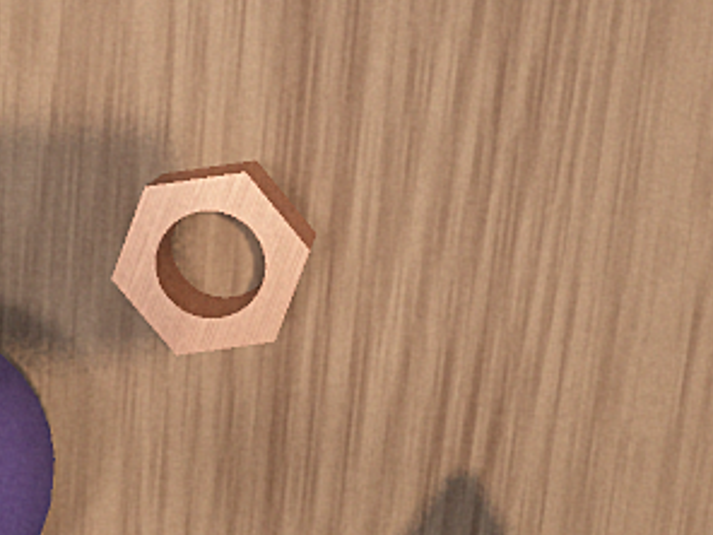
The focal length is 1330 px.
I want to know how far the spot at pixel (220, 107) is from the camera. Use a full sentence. The spot at pixel (220, 107) is at a depth of 26 cm.
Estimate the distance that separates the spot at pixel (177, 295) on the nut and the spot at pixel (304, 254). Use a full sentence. Taking depth into account, the spot at pixel (177, 295) on the nut and the spot at pixel (304, 254) are 3 cm apart.
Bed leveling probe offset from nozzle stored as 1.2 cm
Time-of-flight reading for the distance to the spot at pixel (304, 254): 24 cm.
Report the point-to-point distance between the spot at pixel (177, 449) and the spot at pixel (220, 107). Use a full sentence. Measured in 3D, the distance from the spot at pixel (177, 449) to the spot at pixel (220, 107) is 7 cm.
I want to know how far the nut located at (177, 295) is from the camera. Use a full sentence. The distance from the camera to the nut located at (177, 295) is 25 cm.
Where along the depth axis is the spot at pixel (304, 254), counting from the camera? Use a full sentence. The distance from the camera to the spot at pixel (304, 254) is 24 cm.
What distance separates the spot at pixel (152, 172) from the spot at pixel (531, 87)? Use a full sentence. A string stretched from the spot at pixel (152, 172) to the spot at pixel (531, 87) would measure 7 cm.
